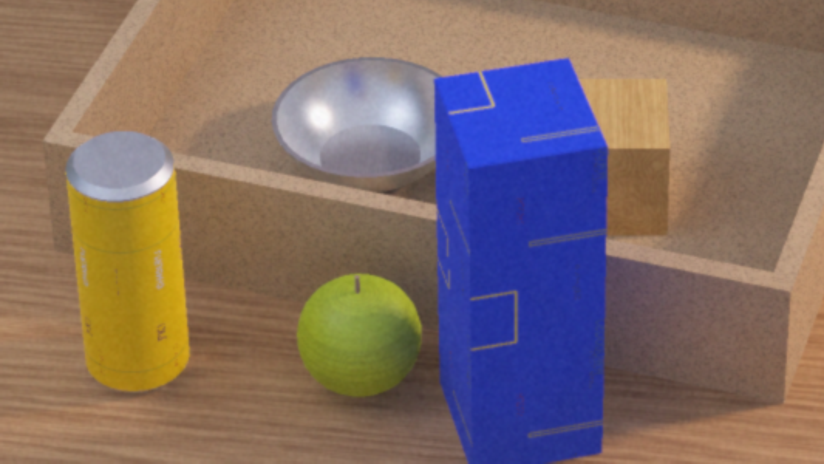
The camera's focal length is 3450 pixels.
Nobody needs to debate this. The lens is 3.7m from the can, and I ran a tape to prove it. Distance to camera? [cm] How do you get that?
Distance = 370.0 cm (your figure)
Answer: 370.0 cm
